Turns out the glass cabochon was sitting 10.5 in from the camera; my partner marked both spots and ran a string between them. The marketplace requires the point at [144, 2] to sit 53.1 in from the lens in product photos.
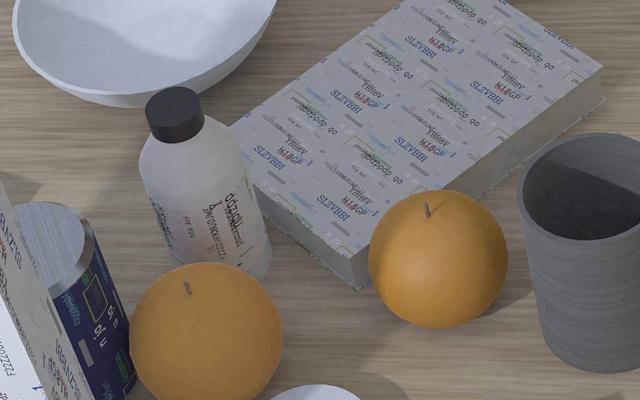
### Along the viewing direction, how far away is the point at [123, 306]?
approximately 51.8 in

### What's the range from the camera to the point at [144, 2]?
approximately 58.2 in

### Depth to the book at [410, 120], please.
approximately 52.4 in

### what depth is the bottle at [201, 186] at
approximately 48.8 in

